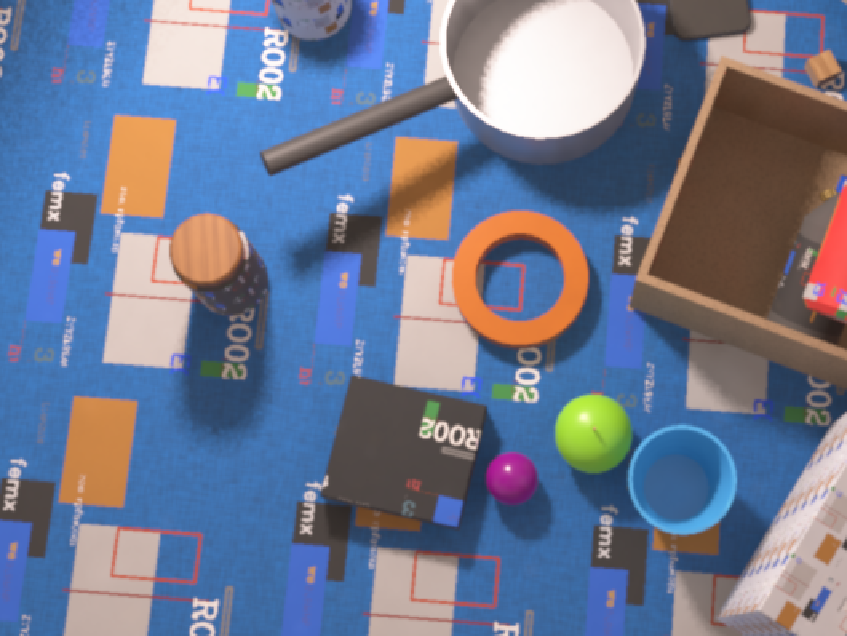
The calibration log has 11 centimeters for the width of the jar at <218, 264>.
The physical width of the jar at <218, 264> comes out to 11 centimeters.
